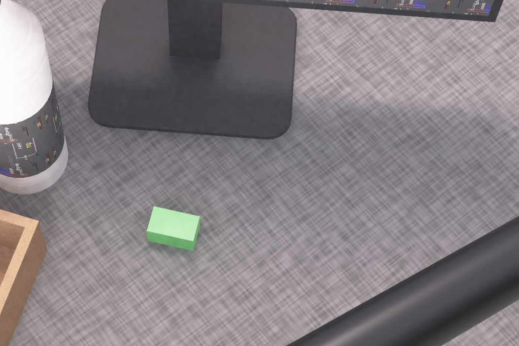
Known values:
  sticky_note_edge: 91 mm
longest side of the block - 50 mm
